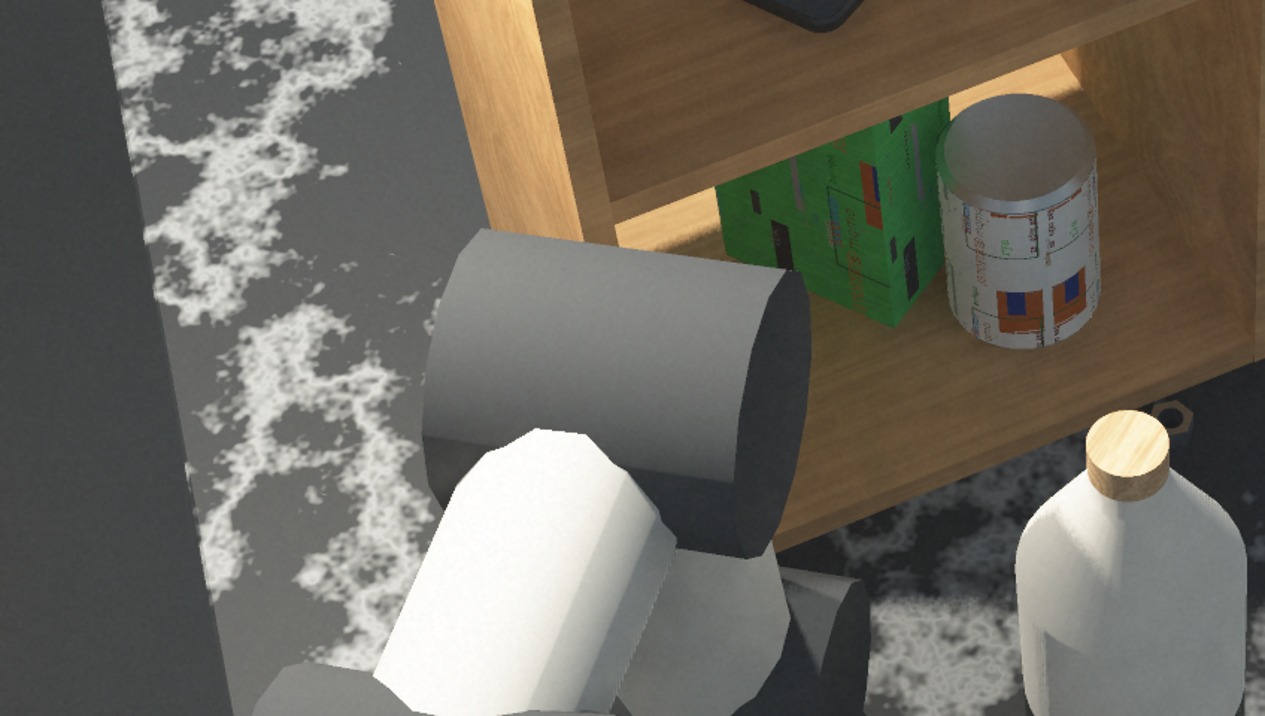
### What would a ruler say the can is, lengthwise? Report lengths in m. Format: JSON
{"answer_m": 0.12}

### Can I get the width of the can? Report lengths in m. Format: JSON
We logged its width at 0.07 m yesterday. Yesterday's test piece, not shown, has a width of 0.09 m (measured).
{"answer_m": 0.07}

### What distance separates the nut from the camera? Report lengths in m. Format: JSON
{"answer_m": 1.59}

